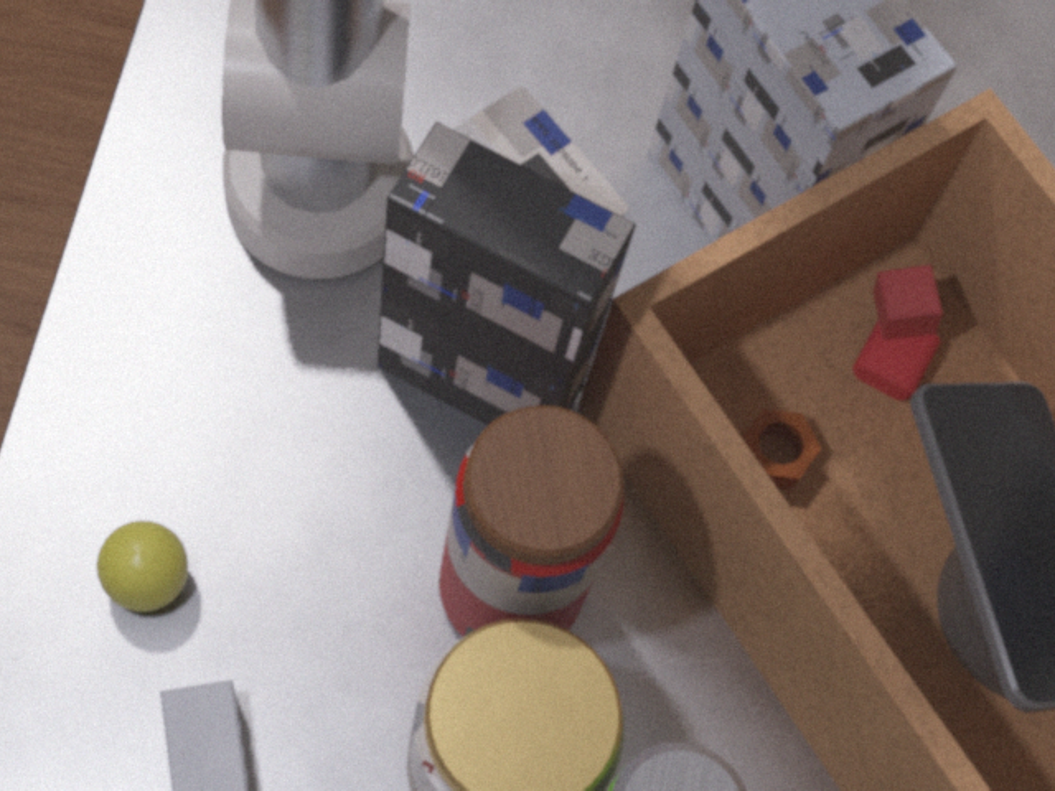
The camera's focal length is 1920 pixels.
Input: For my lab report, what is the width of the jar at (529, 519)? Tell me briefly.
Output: Roughly 6.3 centimeters.
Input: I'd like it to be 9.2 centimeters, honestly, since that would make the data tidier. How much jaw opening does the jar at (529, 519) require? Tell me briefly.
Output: I'd put it at 6.3 centimeters.
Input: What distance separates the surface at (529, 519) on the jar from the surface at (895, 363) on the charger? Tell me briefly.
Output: ~25.6 centimeters
